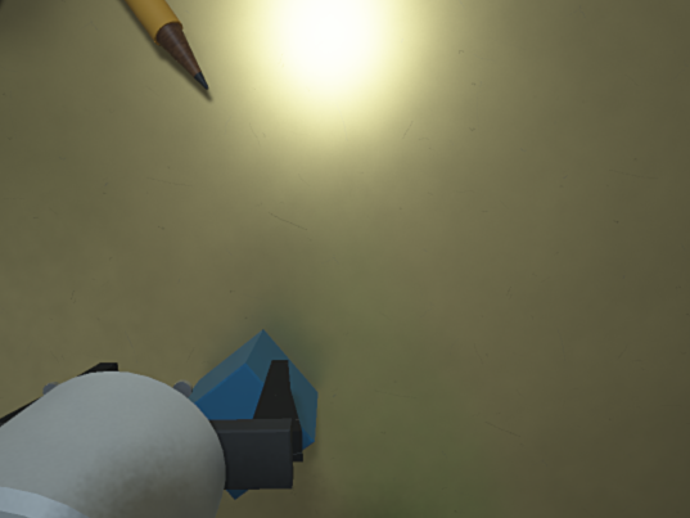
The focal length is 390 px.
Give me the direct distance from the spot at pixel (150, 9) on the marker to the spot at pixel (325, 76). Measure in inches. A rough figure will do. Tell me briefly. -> Around 4 inches, point to point.
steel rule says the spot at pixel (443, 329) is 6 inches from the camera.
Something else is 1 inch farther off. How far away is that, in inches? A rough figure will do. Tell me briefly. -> That comes to 7 inches.
